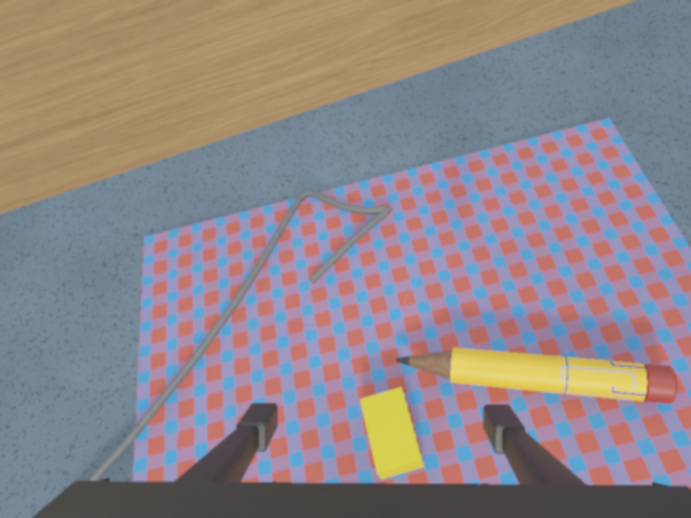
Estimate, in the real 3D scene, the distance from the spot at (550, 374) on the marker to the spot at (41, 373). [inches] Straight line: 9 in.
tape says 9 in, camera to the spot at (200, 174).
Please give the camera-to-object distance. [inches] The stated value is 9 in.
